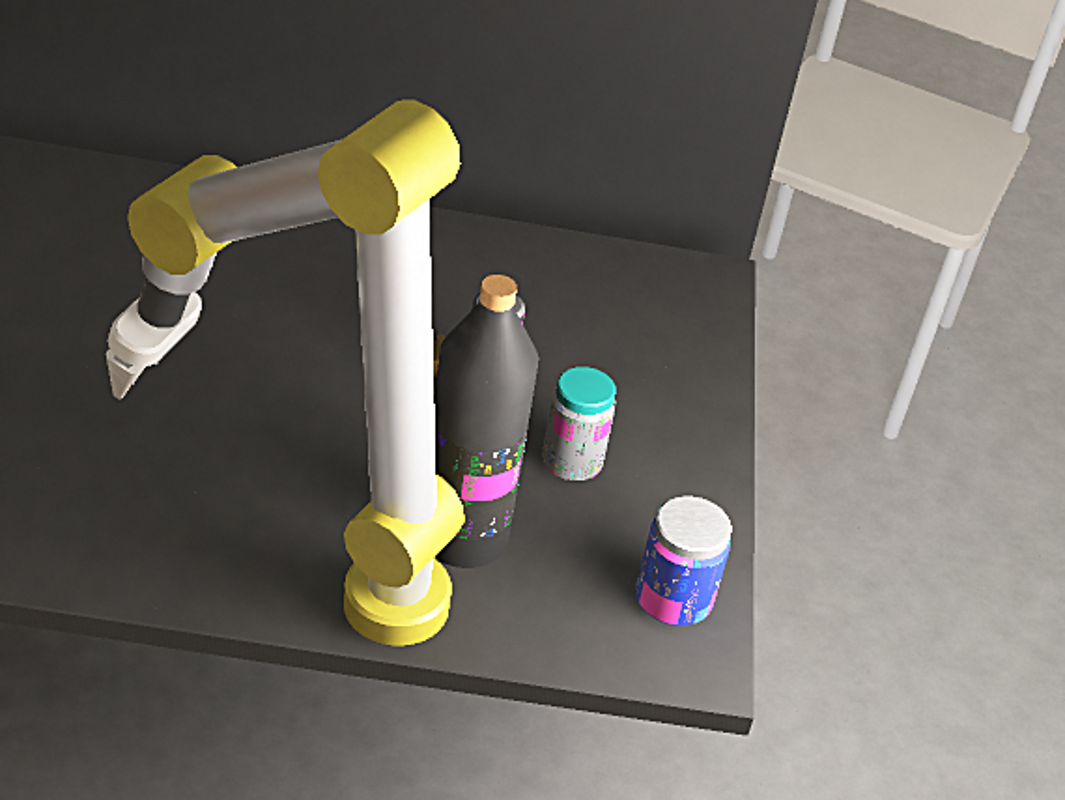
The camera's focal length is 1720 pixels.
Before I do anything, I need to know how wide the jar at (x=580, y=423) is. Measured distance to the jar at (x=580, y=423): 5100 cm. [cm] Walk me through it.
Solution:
5100 cm can't be right, so I'll go by the picture.
Distance from the camera ~ 170.9 cm
Opposite edges: (550, 418), (610, 430)
Size in pixels = sqrt((610 - 550)**2 + (430 - 418)**2) = 61 px
Physical size = distance from the camera * size in pixels / focal length = 170.9 * 61 / 1720 = 6.1 cm
